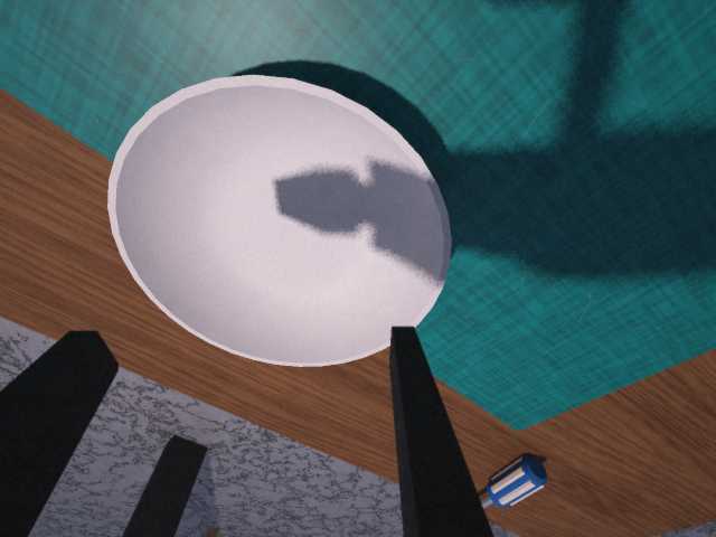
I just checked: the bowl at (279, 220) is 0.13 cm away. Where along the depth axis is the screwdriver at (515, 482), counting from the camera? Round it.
Depth: 30 cm.
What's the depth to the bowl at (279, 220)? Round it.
That 0.13 cm doesn't fit this picture. I'd estimate 17 cm.
